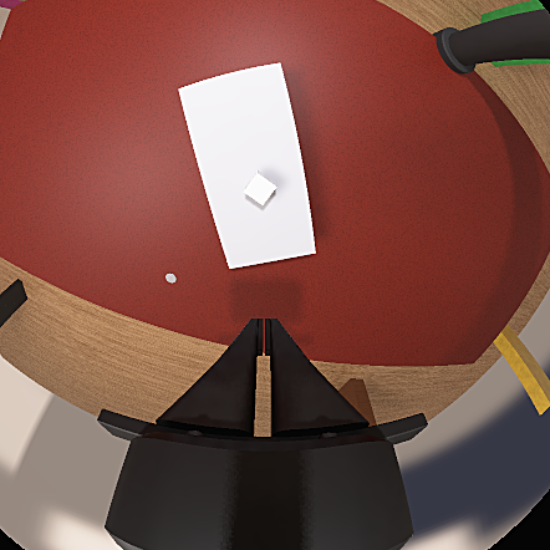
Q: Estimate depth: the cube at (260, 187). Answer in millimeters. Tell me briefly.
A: Roughly 251 mm.
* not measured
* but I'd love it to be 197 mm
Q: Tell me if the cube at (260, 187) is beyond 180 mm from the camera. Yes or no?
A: Yes.
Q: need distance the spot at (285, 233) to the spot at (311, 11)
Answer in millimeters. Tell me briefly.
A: Looks like 341 mm.
